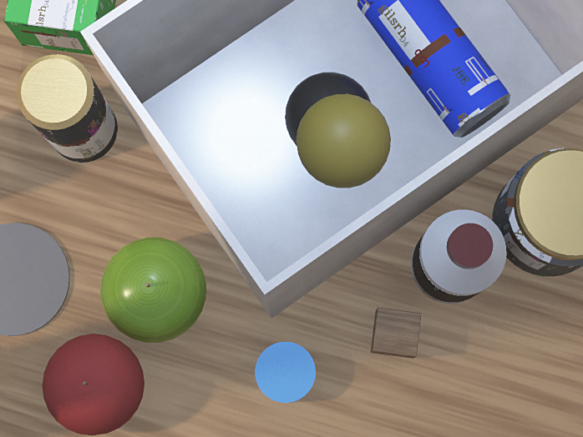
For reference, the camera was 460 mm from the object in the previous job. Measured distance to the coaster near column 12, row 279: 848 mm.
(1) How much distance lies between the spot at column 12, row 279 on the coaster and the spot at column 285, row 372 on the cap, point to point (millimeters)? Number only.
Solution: 180
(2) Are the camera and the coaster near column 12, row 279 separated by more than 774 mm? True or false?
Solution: true
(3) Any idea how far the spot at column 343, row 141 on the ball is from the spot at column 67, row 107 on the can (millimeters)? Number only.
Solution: 155
